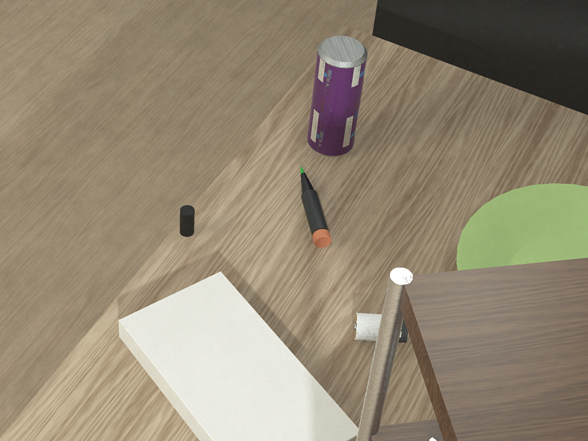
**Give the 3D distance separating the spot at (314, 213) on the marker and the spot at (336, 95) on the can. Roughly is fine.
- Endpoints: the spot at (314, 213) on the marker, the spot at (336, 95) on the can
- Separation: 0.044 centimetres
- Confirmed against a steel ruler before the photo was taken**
Roughly 13 centimetres. The 0.044 centimetres figure must have the wrong number or unit.

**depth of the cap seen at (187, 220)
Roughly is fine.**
about 122 centimetres

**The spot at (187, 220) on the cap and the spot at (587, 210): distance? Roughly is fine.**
about 43 centimetres

